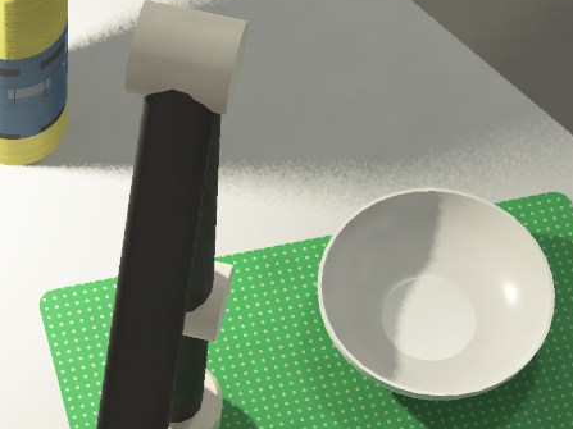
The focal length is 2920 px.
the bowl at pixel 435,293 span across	0.18 m
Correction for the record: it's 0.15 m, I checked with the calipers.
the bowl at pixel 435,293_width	0.15 m
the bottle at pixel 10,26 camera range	1.79 m
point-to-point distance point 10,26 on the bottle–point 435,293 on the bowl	0.33 m
